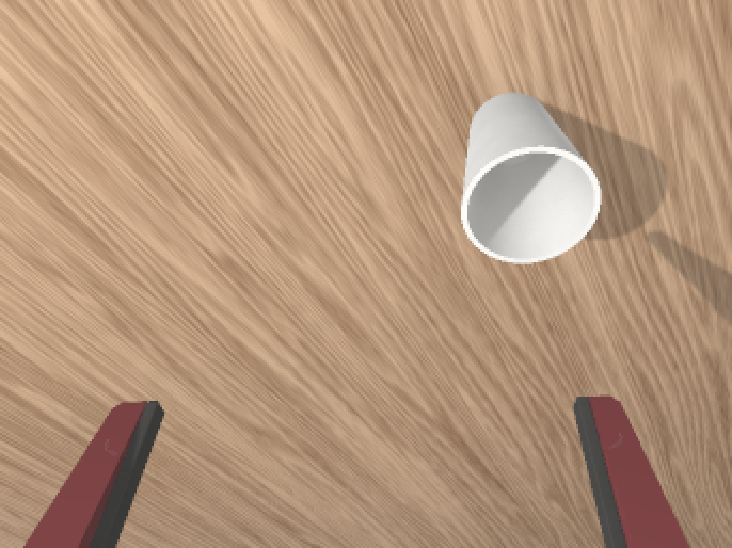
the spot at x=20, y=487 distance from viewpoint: 655 millimetres
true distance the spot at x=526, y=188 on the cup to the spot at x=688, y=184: 118 millimetres
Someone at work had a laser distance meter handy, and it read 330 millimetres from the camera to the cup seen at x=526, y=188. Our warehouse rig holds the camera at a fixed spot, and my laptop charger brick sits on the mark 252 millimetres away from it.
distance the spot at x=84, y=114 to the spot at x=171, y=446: 354 millimetres
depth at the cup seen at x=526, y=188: 330 millimetres
